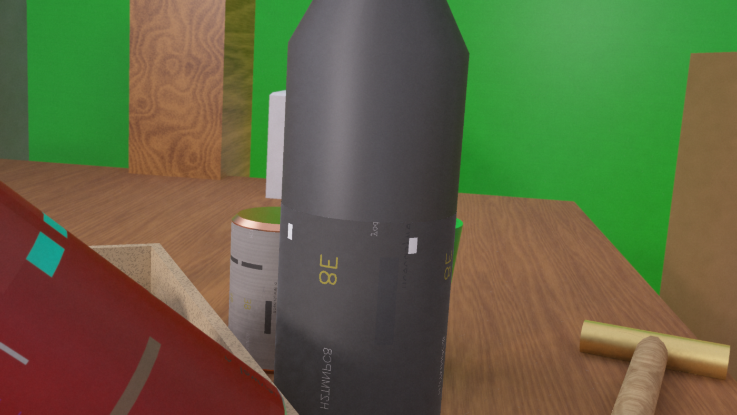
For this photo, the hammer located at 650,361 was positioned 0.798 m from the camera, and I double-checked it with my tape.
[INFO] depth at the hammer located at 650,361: 0.798 m
